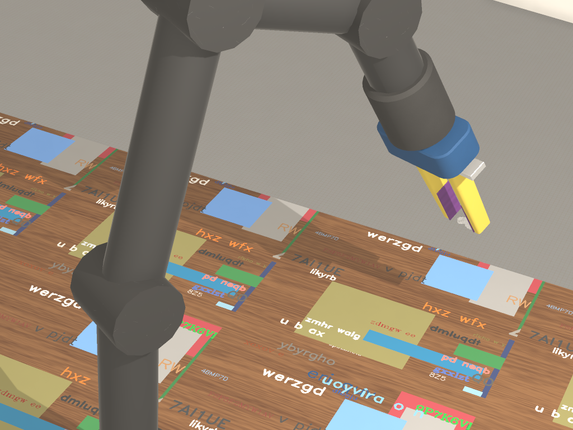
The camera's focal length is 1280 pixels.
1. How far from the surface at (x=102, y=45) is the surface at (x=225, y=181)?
~752 mm
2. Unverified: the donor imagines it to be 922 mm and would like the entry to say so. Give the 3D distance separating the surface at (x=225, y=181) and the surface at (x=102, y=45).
~752 mm
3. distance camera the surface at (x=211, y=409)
~1075 mm
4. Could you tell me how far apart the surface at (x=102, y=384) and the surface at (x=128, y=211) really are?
~149 mm
